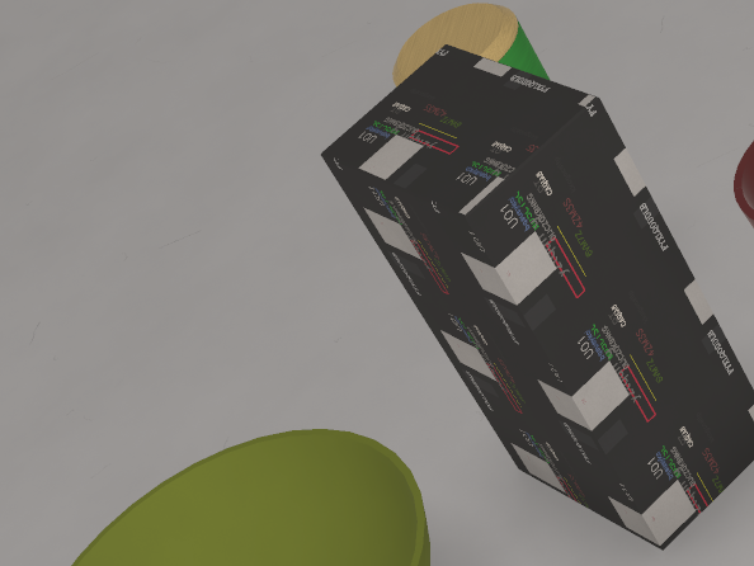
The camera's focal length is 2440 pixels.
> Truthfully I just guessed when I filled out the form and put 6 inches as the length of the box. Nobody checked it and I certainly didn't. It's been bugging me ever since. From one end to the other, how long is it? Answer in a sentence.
The longest visible dimension of the box is 7 inches.
